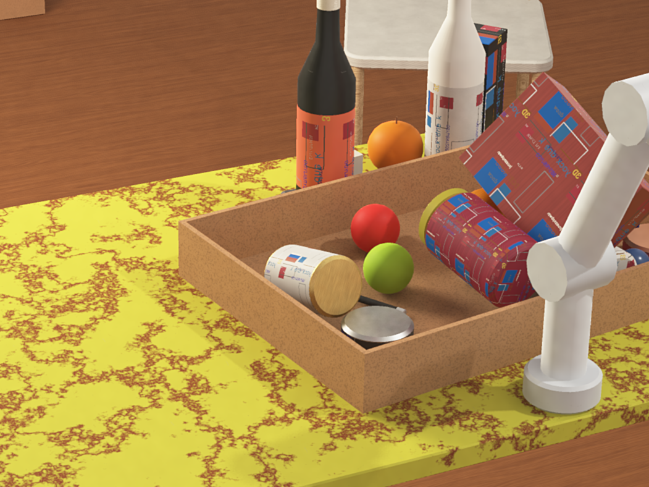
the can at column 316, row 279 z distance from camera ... 242 cm
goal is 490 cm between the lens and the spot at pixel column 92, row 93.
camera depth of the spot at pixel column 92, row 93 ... 536 cm
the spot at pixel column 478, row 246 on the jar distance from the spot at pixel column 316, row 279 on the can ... 19 cm
